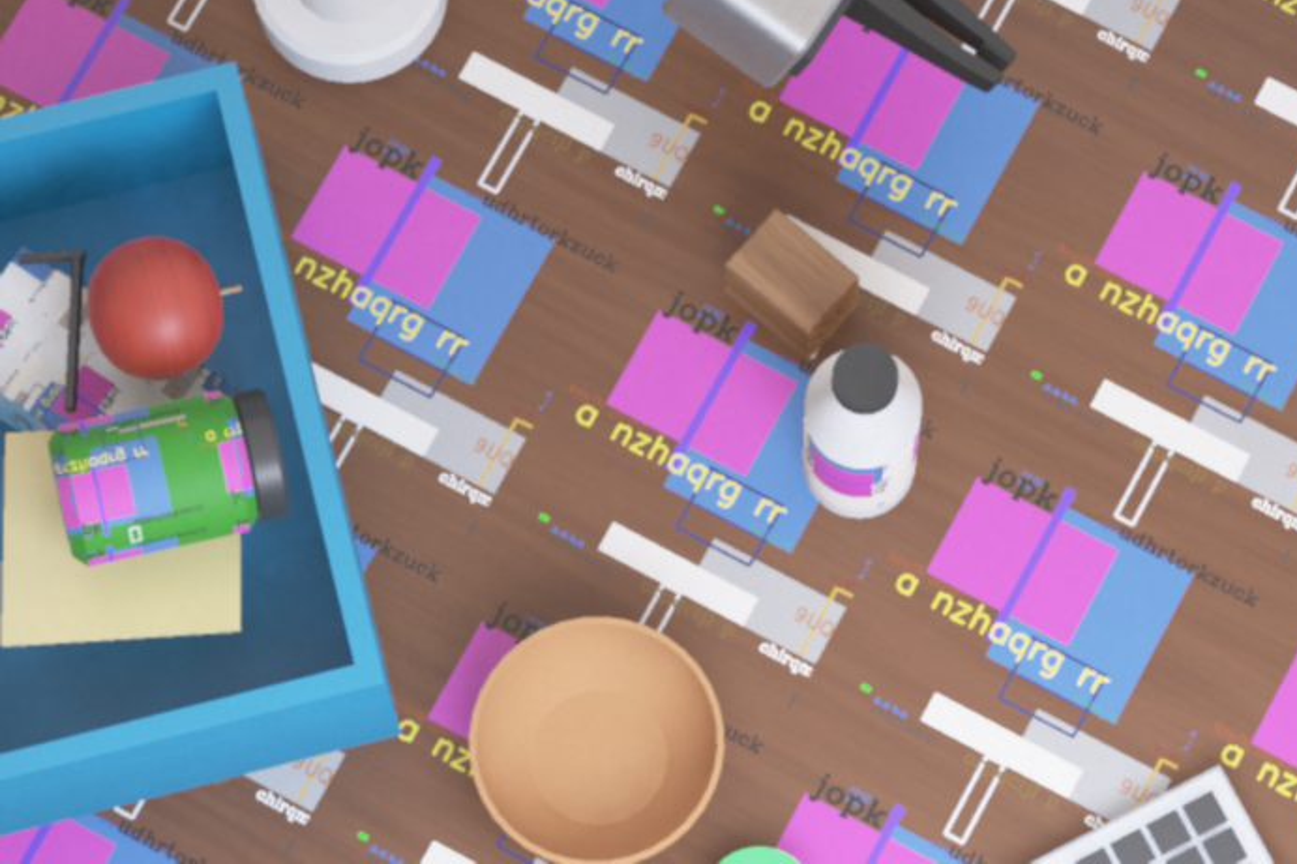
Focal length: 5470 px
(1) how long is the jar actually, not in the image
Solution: Roughly 0.1 meters
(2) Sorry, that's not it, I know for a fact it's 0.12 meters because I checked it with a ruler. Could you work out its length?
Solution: 0.12 meters
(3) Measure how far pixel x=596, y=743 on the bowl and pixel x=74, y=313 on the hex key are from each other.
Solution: Roughly 0.38 meters
